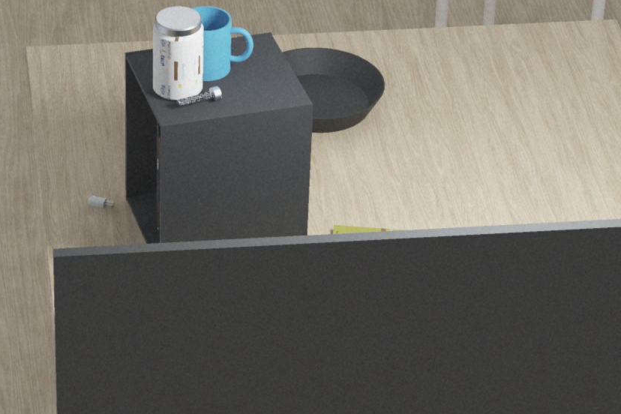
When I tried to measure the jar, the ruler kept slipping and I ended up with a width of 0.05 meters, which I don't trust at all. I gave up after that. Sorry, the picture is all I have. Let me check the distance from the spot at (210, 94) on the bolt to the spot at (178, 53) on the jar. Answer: 0.09 meters.
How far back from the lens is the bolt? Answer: 4.18 meters.
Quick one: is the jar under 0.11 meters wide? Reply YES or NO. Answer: YES.
